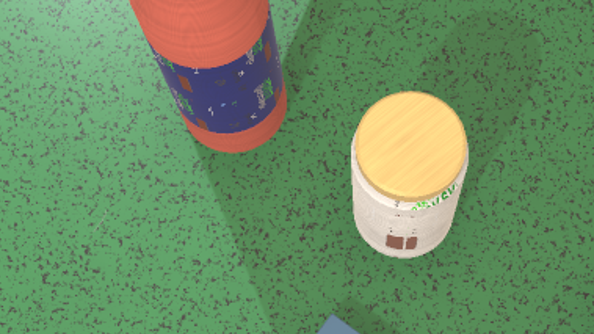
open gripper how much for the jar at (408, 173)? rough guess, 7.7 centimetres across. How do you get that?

Distance ≈ 63.9 cm
Edge pixels: (351, 174), (464, 174)
Size in the image = 464 − 351 = 113 px
Focal length ≈ 1100 px
True size = distance × size in the image / focal length = 63.9 × 113 / 1100 = 6.6 cm
